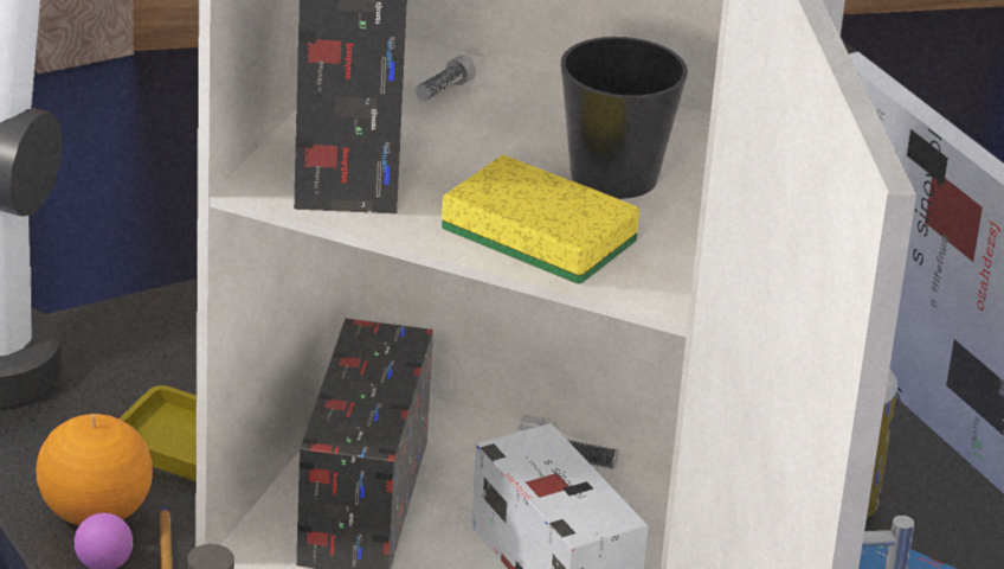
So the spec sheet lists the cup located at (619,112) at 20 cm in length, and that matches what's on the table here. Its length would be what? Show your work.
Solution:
Actual size = 20.0 cm (from the question)
There's nothing to calculate: the length is 20.0 cm.
